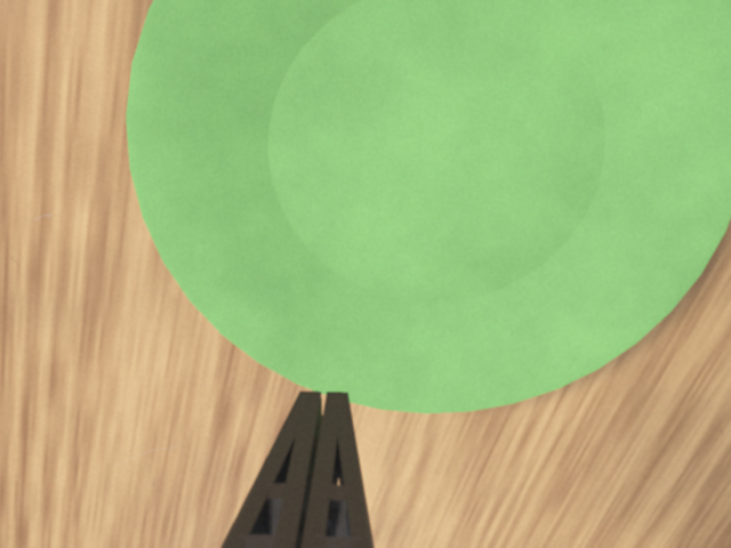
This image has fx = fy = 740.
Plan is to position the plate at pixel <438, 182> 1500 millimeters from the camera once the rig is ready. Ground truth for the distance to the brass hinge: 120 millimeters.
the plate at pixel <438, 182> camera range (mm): 315
